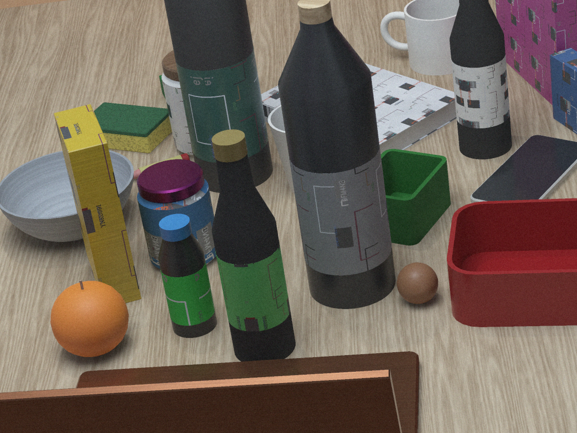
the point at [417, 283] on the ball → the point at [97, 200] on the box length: 0.3 meters
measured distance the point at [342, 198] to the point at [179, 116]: 0.4 meters
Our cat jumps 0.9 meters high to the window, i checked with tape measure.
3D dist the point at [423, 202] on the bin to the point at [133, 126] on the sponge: 0.4 meters
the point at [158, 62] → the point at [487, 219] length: 0.7 meters
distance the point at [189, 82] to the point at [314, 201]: 0.3 meters
